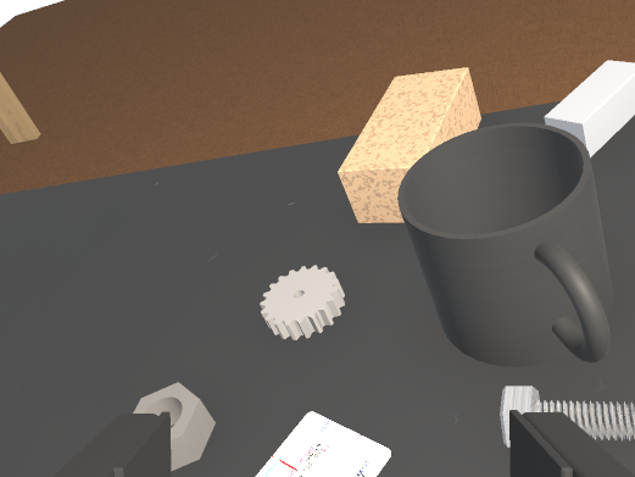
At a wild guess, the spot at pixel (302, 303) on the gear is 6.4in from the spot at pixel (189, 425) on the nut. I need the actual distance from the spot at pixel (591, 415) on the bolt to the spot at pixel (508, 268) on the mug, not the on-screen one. ~2.6in.
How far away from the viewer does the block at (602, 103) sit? ~17.5in.
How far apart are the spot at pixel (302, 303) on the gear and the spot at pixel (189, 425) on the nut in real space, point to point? ~3.8in.
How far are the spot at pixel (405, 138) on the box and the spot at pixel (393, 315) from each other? ~4.7in.
